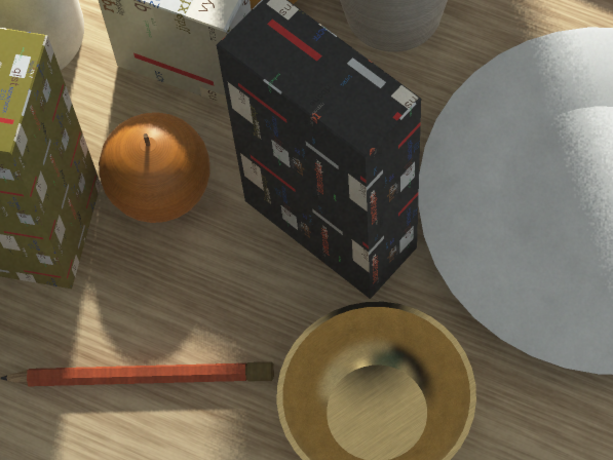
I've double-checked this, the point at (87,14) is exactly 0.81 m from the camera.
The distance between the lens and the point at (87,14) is 0.81 m.
